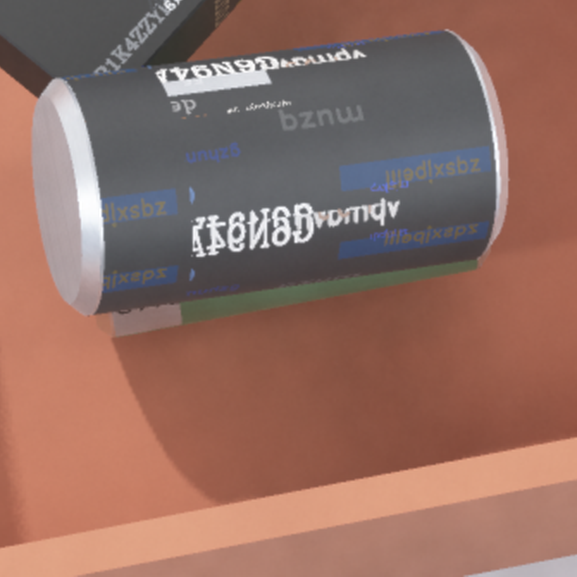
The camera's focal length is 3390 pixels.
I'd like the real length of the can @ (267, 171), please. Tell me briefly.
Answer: Around 13.1 cm, longest side.
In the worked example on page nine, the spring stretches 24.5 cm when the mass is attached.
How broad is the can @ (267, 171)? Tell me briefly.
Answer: About 6.5 cm across.
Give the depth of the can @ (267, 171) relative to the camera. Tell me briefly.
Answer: 91.7 cm.
